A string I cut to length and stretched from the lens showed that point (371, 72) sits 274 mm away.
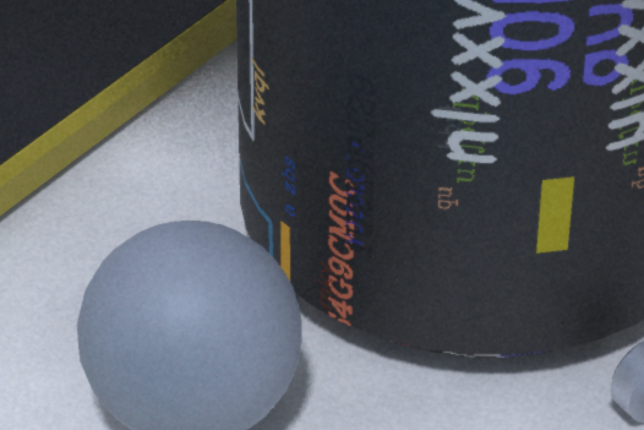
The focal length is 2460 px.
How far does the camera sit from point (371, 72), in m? 0.274 m.
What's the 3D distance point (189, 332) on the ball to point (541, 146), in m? 0.045 m.
